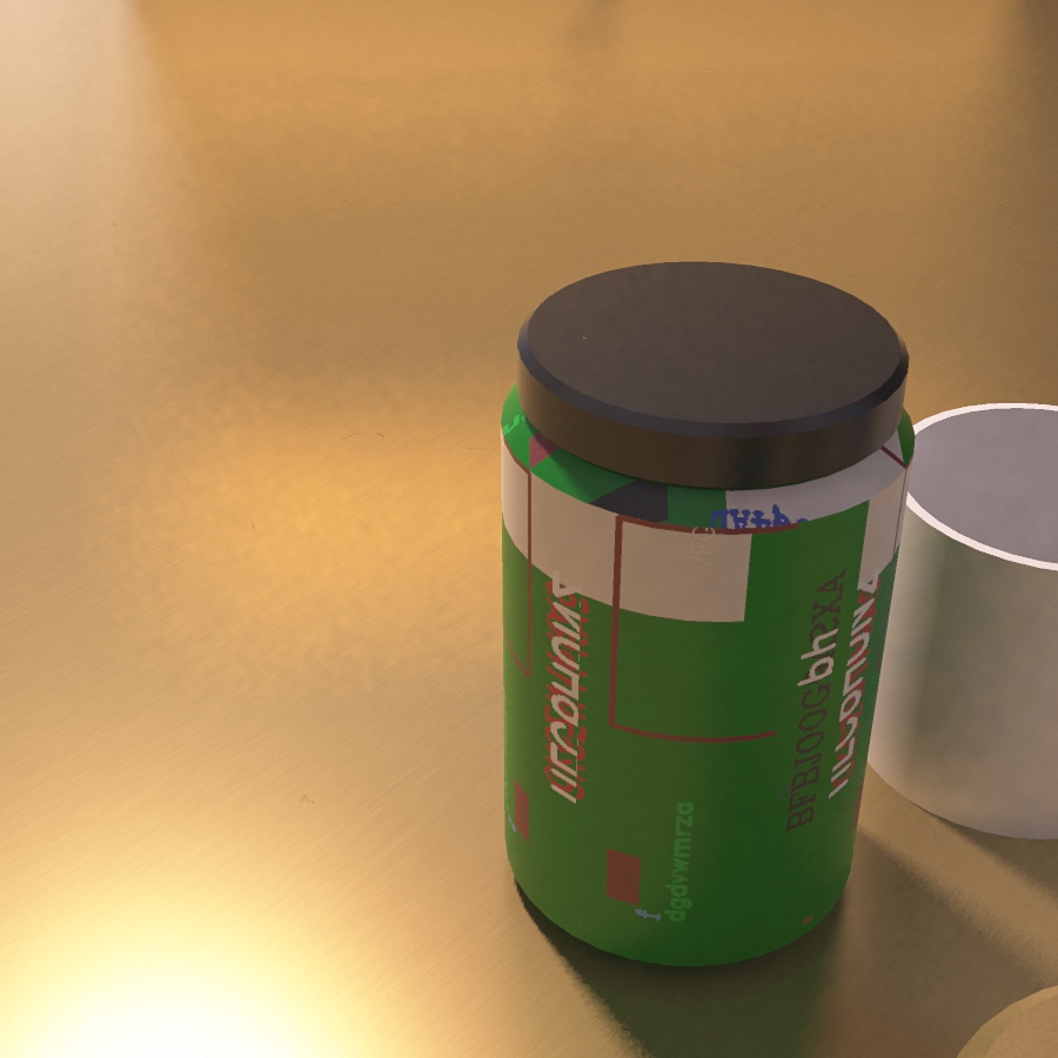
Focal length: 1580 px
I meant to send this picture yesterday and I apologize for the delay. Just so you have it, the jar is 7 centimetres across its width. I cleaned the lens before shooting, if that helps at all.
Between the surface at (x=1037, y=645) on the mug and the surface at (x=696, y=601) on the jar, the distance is 9 centimetres.
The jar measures 7 centimetres across.
